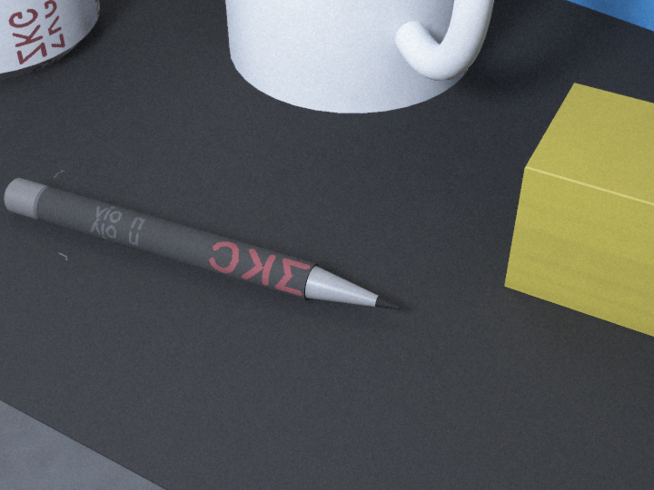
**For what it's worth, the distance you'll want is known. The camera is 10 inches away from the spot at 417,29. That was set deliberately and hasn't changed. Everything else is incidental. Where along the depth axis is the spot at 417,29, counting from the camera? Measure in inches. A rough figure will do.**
10 inches

